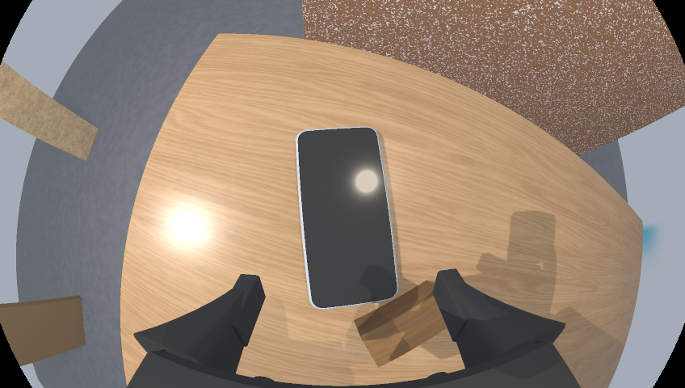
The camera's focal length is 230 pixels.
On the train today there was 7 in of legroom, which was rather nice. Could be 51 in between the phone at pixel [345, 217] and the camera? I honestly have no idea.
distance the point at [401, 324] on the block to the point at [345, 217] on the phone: 3.5 in
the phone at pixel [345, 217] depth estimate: 6.7 in
